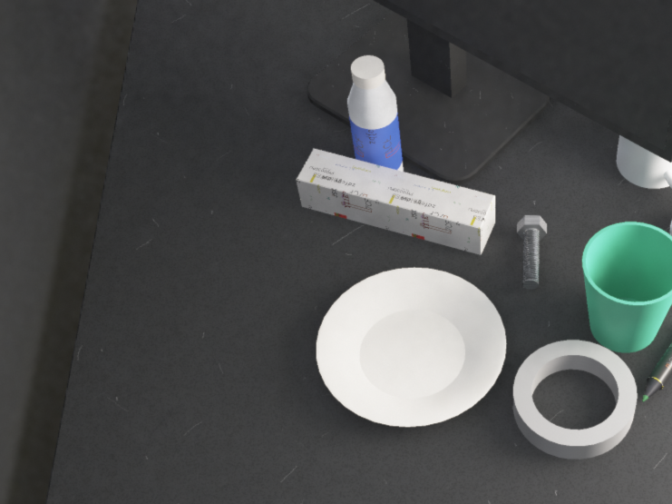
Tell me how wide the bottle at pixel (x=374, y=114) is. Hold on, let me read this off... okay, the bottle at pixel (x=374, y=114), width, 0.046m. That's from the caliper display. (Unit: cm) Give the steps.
Physical size = 4.6 cm, as given
Answer: 4.6 cm
